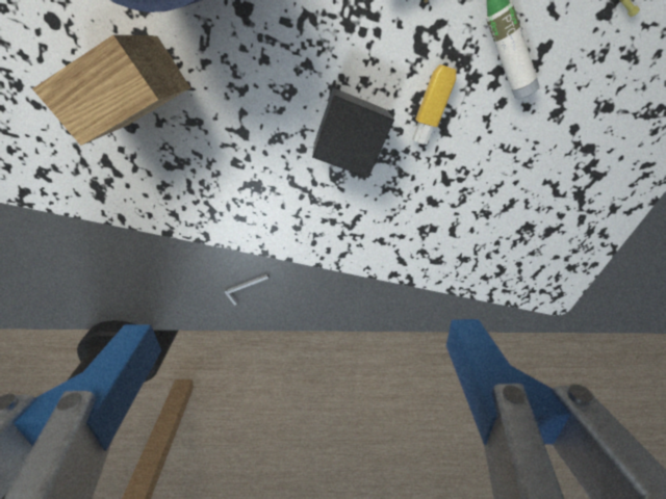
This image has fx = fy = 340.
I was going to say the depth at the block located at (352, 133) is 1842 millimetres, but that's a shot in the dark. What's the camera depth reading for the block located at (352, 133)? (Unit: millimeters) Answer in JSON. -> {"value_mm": 244}
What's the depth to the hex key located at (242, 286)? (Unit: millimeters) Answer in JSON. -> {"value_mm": 364}
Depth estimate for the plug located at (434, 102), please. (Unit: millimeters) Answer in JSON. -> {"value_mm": 264}
